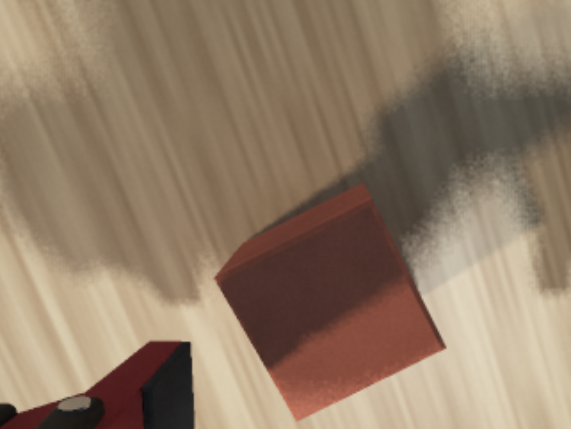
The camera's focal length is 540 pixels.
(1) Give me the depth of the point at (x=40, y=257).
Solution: about 0.171 m
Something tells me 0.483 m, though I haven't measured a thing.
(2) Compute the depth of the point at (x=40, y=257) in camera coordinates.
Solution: about 0.171 m
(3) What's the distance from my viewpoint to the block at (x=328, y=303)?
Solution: about 0.122 m
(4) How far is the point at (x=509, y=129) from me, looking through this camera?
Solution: about 0.15 m
